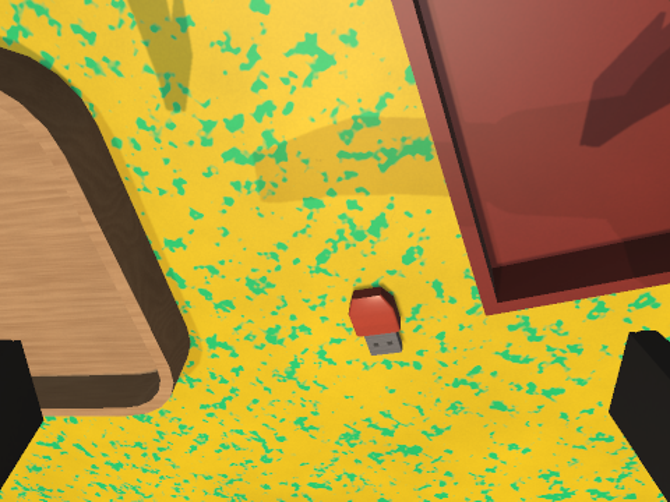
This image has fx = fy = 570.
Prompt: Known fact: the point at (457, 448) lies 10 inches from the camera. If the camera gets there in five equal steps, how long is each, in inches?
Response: 2 inches

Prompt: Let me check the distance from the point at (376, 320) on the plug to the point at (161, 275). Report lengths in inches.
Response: 3.2 inches

